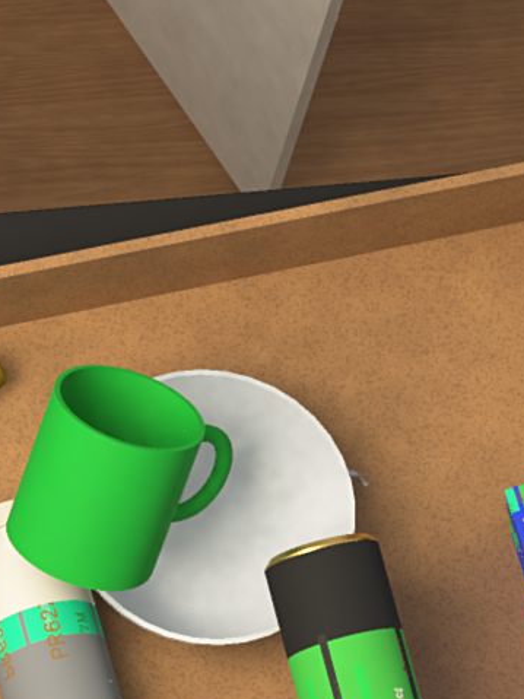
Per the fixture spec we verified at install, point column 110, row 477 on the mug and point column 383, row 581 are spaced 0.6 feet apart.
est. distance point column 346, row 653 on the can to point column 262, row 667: 0.4 feet
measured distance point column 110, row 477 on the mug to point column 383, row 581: 0.6 feet
